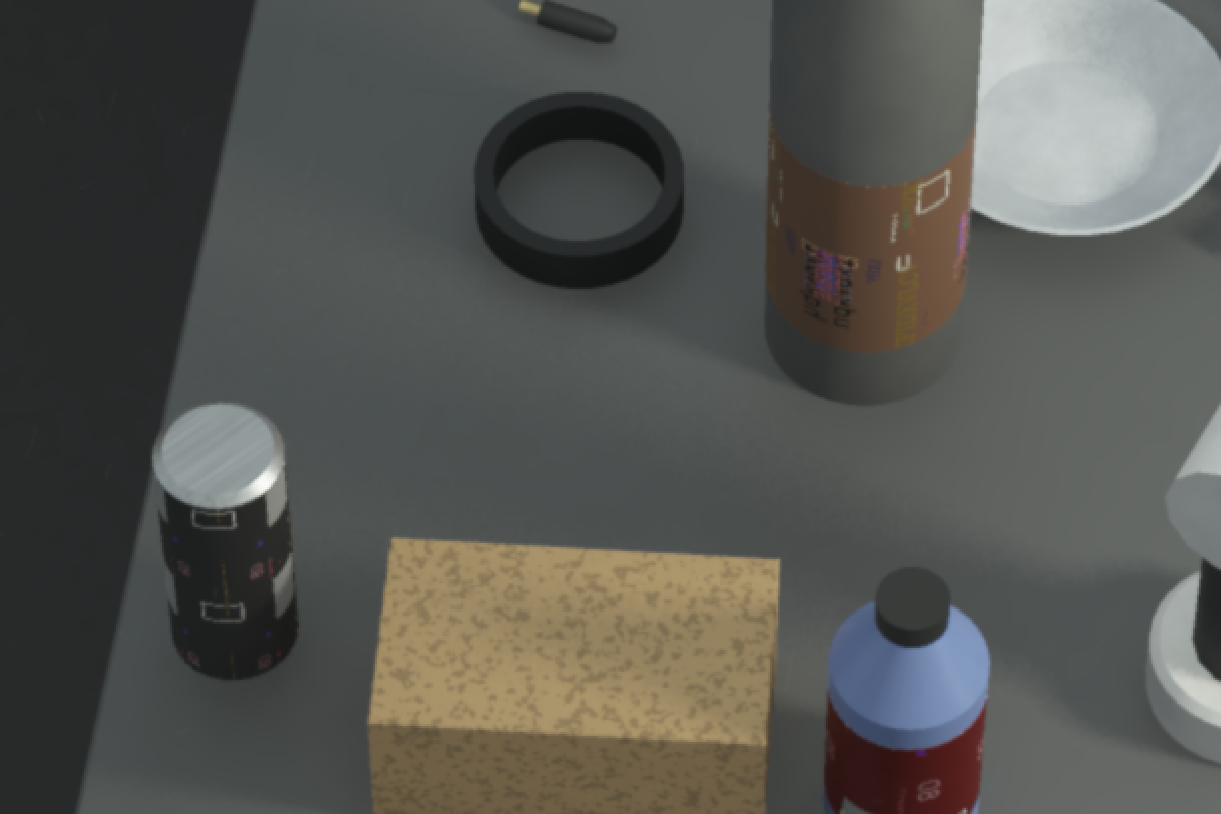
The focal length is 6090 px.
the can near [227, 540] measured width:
0.05 m
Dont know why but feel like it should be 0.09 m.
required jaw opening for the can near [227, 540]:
0.05 m
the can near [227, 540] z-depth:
2.47 m
